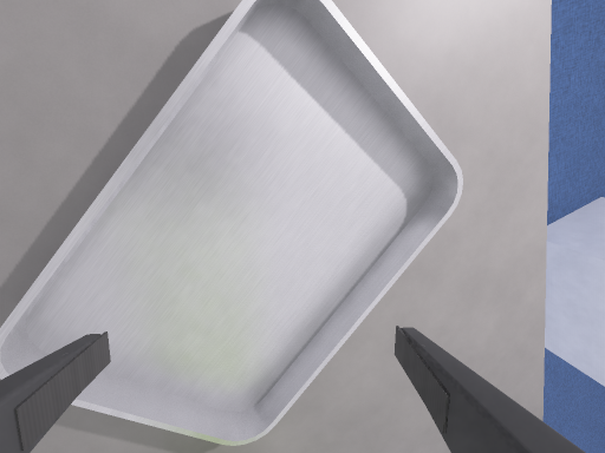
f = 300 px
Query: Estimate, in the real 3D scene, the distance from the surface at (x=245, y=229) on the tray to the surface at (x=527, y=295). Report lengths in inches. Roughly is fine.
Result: 13
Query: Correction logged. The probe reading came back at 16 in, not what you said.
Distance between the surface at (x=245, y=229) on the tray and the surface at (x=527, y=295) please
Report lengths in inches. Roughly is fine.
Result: 16
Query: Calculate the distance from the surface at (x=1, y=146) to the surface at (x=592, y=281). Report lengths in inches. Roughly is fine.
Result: 93
